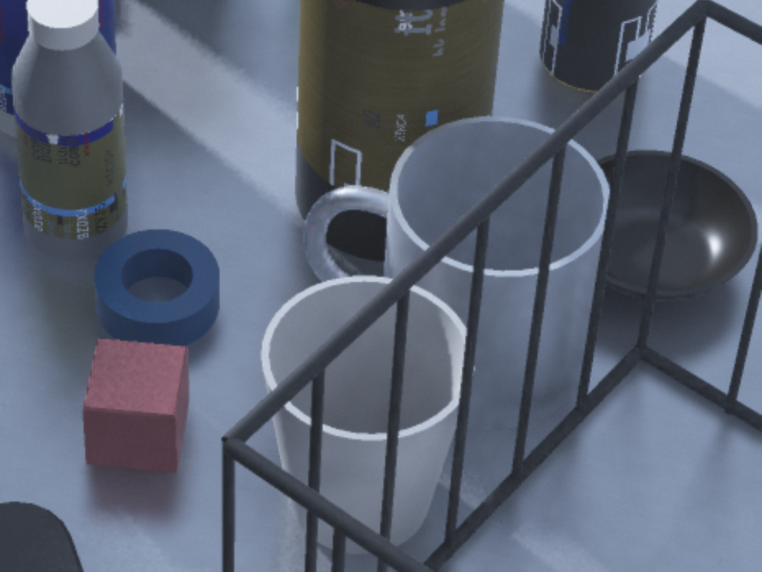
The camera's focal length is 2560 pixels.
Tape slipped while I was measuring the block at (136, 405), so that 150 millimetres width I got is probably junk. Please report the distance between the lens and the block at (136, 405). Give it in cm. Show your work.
True size ≈ 4.6 cm
Endpoints: (83, 400), (187, 410)
Size in pixels = sqrt((187 - 83)^2 + (410 - 400)^2) = 104 px
Depth = focal length * true size / size in pixels = 2560 * 4.6 / 104 = 113.2 cm
